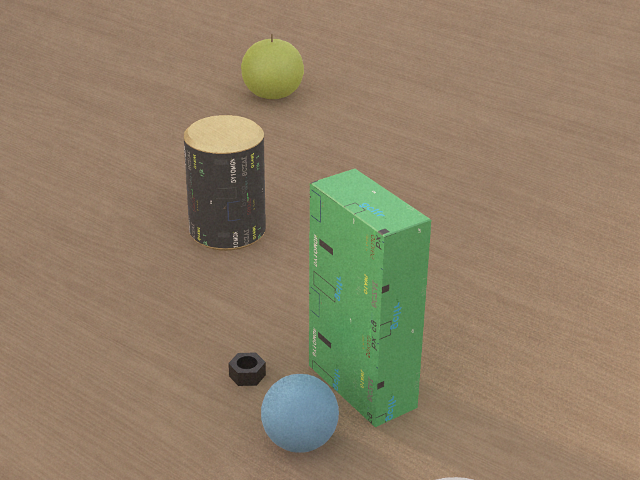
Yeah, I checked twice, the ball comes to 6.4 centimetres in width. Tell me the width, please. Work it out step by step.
True size ≈ 6.4 cm (given)
There's nothing to calculate: the width is 6.4 cm.
